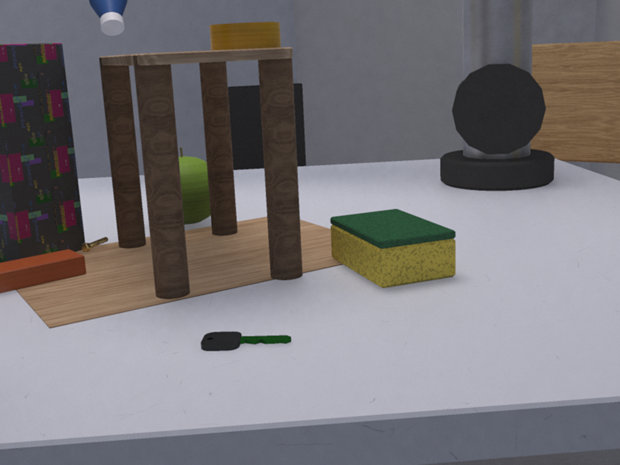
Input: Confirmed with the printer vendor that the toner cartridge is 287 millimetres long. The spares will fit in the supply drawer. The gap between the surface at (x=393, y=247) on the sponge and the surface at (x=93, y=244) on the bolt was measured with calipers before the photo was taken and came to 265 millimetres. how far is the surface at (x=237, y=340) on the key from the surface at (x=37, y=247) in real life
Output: 250 millimetres.
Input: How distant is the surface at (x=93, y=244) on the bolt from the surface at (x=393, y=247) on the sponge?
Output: 265 millimetres.
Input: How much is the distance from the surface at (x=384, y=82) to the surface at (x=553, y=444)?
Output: 3524 millimetres.
